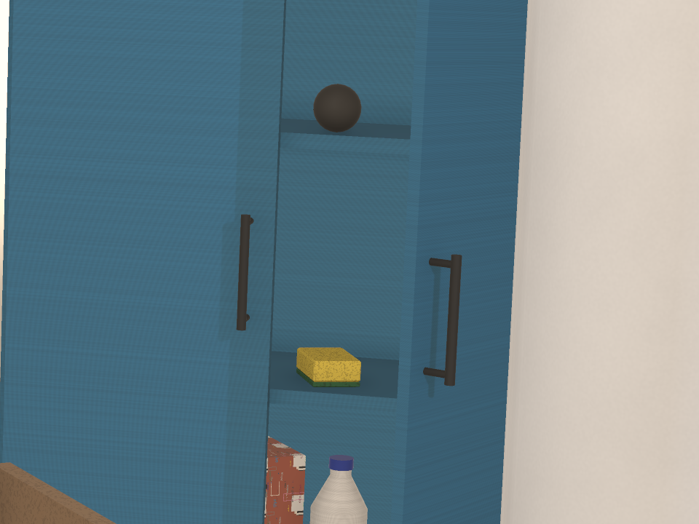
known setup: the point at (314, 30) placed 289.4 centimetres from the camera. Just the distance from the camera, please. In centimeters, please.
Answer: 289.4 centimetres
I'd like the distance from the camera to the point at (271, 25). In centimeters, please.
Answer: 260.5 centimetres
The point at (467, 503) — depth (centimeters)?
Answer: 245.9 centimetres
